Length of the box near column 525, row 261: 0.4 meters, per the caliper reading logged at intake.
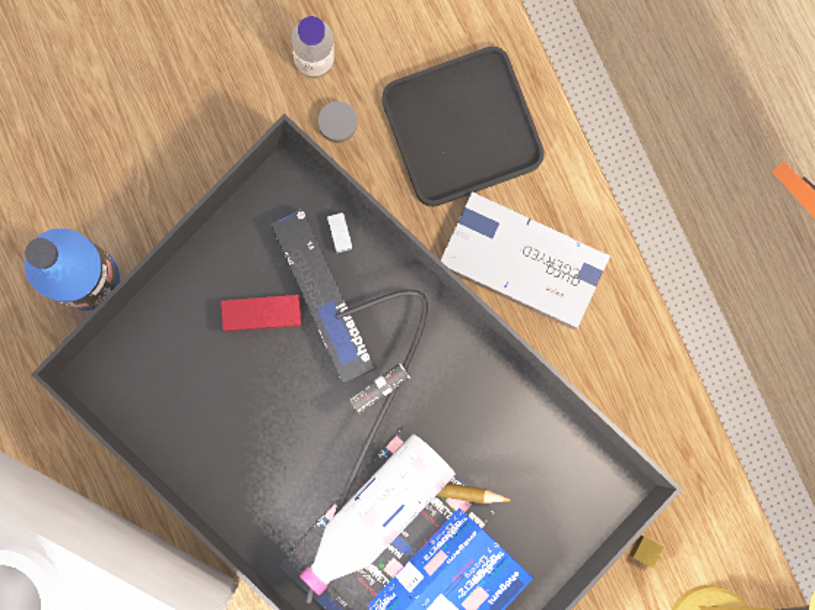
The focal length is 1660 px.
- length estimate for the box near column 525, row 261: 0.4 meters
